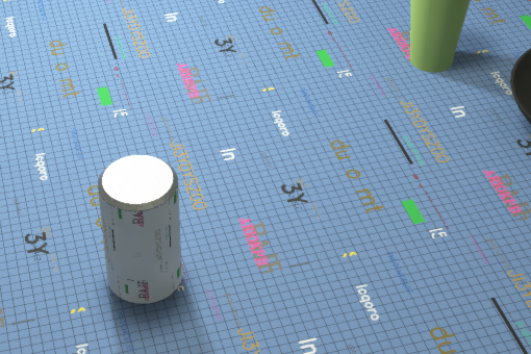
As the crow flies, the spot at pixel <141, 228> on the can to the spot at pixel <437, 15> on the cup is 43 cm.
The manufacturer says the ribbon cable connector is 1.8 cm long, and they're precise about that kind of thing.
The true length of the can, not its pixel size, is 13 cm.
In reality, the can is 6 cm wide.
